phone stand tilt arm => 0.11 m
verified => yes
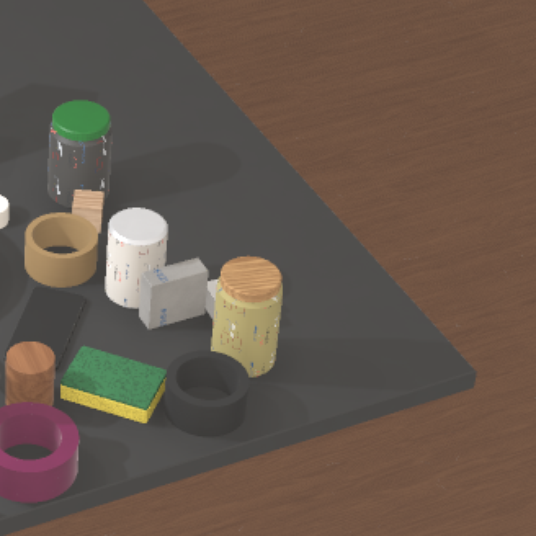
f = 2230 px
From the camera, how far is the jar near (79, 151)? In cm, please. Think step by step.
Real size ~ 7.9 cm
Edges: (50, 153), (110, 155)
Size in the image = sqrt((110 - 50)**2 + (155 - 153)**2) = 60 px
Depth = focal length * real size / size in the image = 2230 * 7.9 / 60 = 293.6 cm
